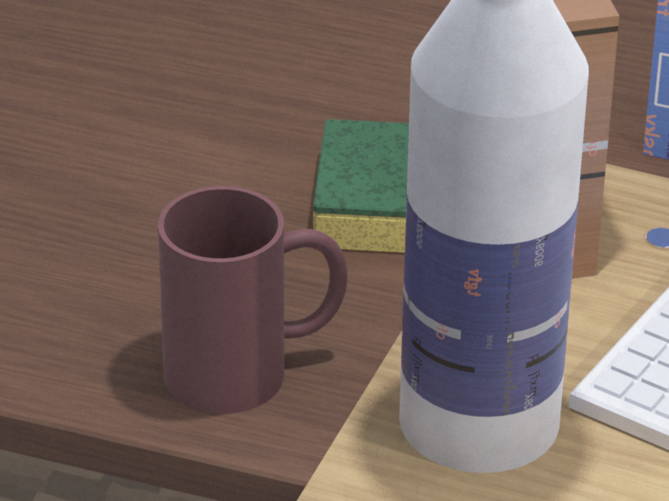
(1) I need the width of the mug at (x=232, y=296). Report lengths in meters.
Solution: 0.1 m.
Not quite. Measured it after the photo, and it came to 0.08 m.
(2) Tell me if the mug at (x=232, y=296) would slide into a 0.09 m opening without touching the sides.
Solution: Yep.
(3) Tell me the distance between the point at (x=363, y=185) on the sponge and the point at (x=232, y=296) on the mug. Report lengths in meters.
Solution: 0.15 m.
